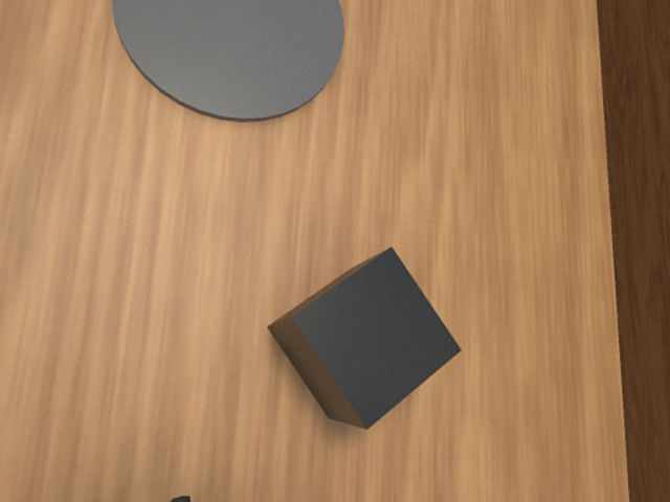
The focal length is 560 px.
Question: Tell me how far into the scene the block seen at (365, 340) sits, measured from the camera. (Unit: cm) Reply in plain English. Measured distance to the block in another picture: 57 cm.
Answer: Along the camera's viewing axis, the block seen at (365, 340) is 19 cm out.

